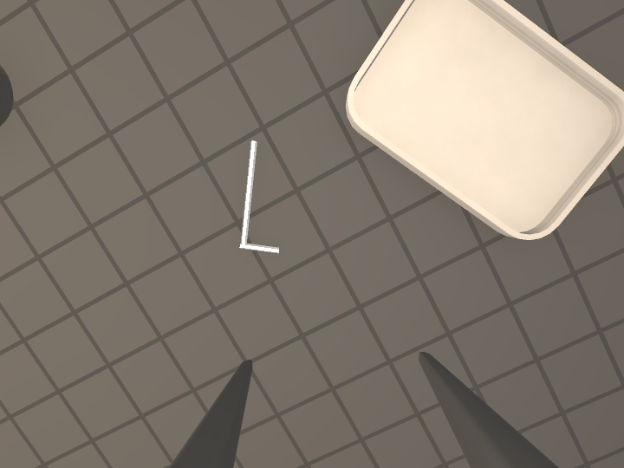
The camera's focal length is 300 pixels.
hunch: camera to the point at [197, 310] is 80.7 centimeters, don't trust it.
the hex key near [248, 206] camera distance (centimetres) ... 21.8
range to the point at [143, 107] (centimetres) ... 21.5
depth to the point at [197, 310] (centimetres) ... 23.3
